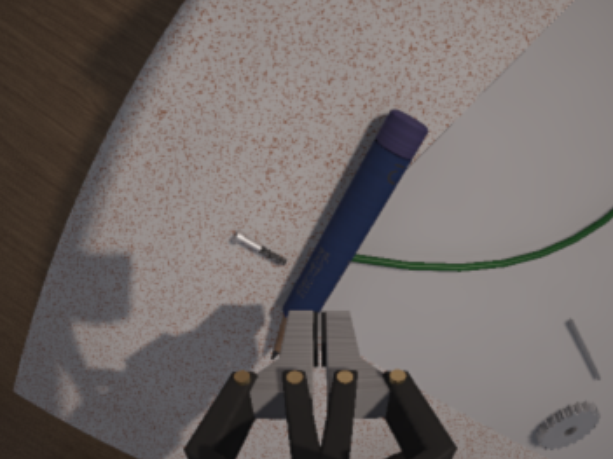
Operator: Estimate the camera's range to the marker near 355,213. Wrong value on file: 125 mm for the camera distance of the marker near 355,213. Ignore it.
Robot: about 170 mm
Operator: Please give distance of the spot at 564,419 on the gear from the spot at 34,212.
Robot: about 1064 mm
